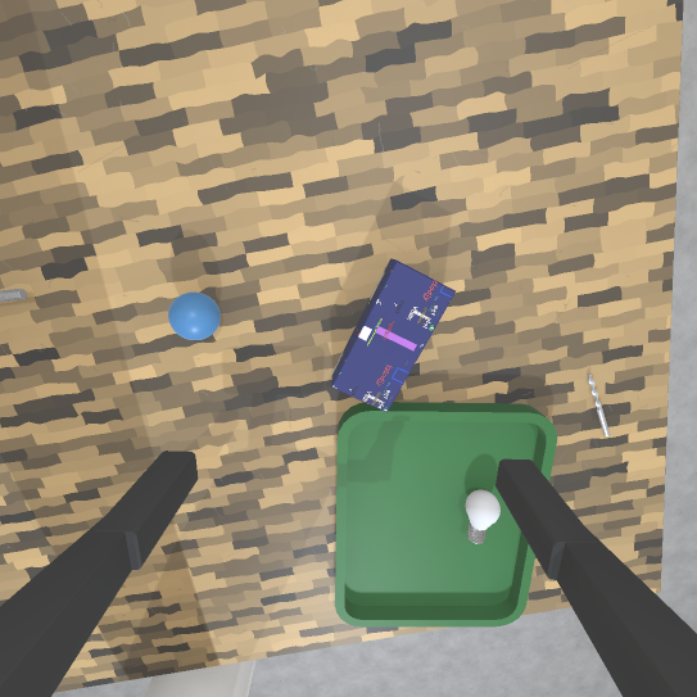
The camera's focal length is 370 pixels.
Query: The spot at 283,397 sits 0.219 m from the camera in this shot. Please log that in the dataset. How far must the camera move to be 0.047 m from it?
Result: 0.172 m
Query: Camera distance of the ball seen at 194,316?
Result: 0.181 m
